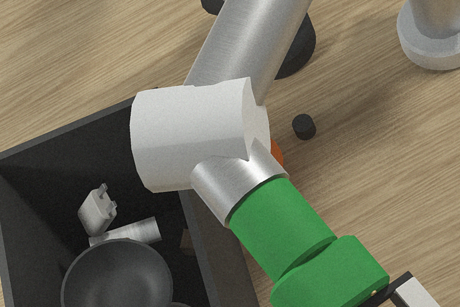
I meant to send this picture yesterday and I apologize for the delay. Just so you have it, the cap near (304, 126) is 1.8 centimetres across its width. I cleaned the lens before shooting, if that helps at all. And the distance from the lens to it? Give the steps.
Physical size = 1.8 cm (your figure)
Edges: (294, 131), (313, 122)
Size in the image = √((313 - 294)² + (131 - 122)²) = 21 px
Focal length ≈ 1080 px
Distance from the camera = focal length × physical size / size in the image = 1080 × 1.8 / 21 = 92.6 cm
